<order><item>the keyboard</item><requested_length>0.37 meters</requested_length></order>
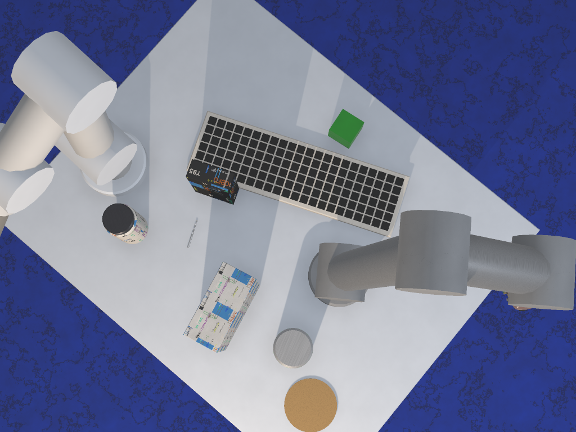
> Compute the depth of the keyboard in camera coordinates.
1.64 meters
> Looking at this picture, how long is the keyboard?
0.43 meters
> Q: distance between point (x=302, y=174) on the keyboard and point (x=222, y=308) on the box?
0.37 meters
